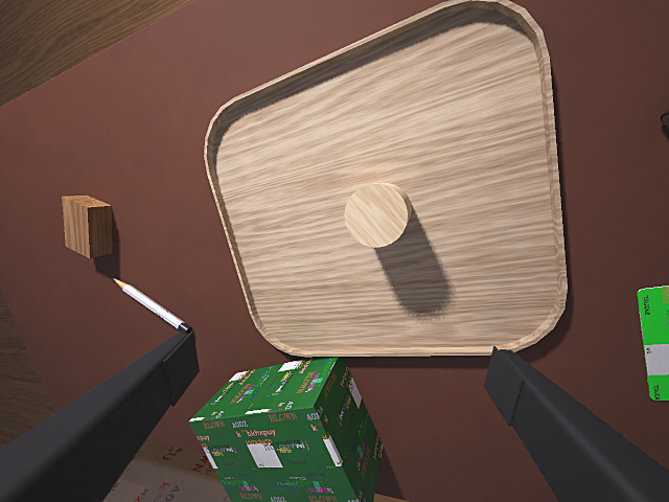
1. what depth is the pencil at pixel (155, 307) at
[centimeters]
33.1
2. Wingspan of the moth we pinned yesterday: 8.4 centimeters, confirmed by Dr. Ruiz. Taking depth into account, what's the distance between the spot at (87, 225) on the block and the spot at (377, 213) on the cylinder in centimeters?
33.9
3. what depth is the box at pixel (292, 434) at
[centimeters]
21.7
